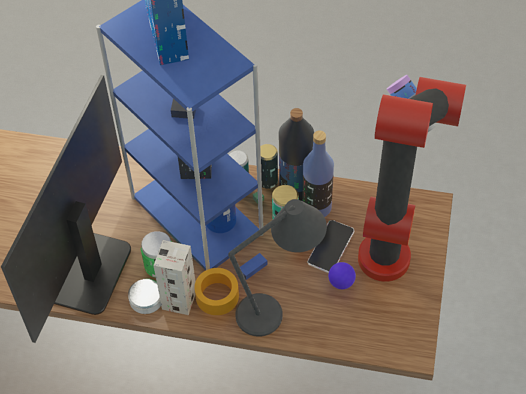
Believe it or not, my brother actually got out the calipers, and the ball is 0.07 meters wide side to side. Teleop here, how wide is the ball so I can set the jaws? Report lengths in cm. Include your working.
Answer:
Actual size = 7.0 cm, as given
No estimate is needed, so the answer is 7.0 cm.
